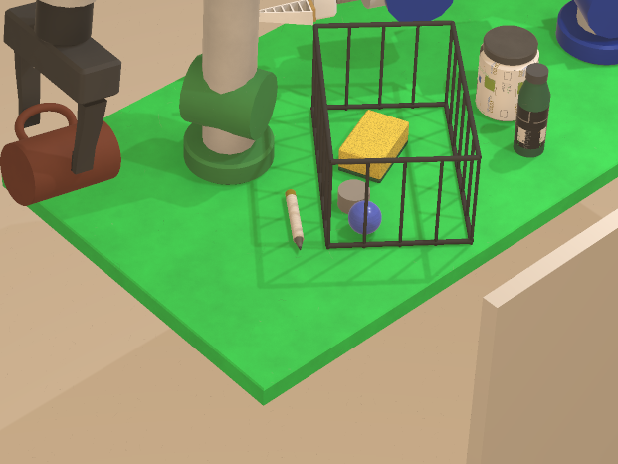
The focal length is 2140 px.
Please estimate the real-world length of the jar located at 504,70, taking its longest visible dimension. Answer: Probably 0.13 meters.
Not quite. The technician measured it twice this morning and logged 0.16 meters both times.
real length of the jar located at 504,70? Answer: The stated value is 0.16 meters.
